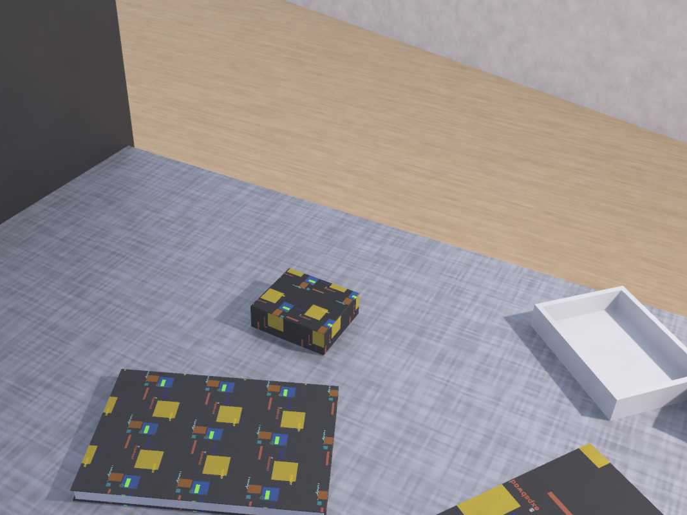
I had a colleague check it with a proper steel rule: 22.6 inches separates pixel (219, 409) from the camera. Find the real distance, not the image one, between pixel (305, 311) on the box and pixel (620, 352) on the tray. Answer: 10.3 inches
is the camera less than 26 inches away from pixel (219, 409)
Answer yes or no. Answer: yes
